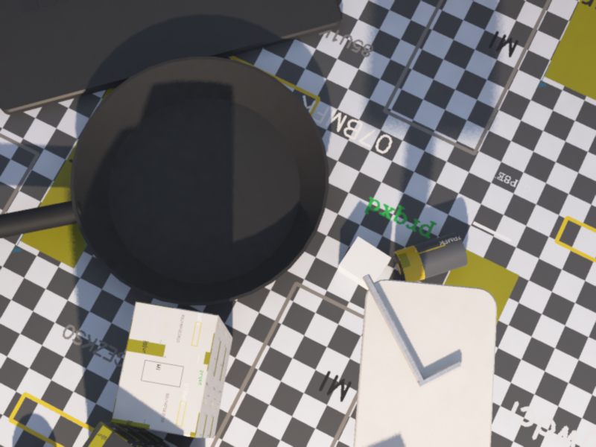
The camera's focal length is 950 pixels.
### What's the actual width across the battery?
It's about 1.2 in across.

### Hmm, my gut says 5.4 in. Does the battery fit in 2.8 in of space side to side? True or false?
true

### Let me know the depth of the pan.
The depth is 36.4 in.

